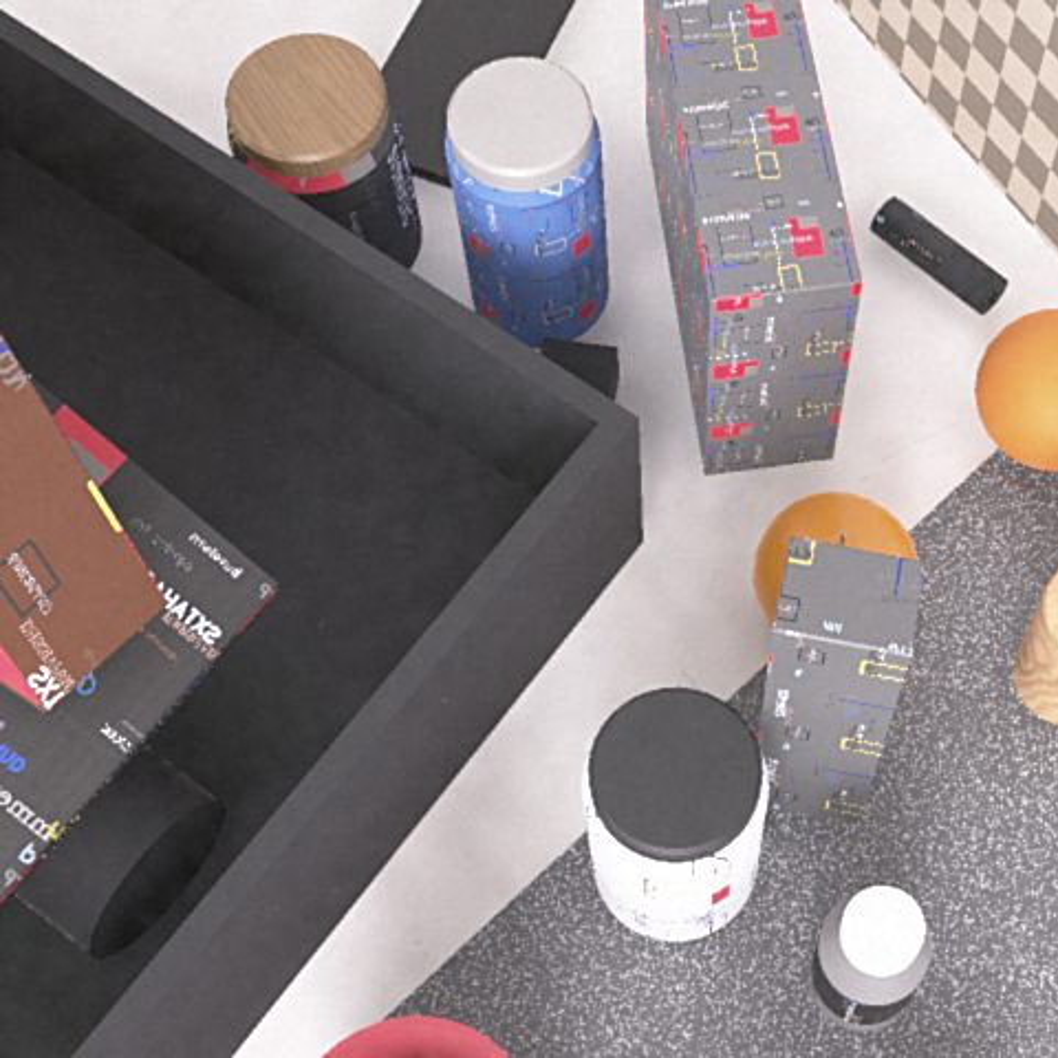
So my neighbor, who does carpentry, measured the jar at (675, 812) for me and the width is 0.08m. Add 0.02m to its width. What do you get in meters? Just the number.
0.1
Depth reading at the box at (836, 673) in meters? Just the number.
0.82
